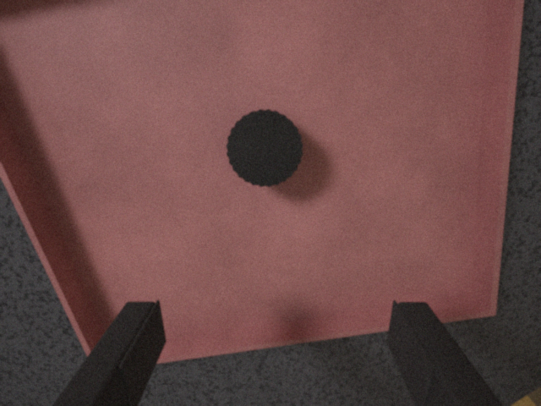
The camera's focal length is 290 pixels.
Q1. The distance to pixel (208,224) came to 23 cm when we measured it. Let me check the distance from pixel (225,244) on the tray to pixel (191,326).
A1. 8.8 cm

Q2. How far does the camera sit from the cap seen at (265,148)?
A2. 18.3 cm

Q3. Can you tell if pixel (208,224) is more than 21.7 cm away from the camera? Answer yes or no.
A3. yes

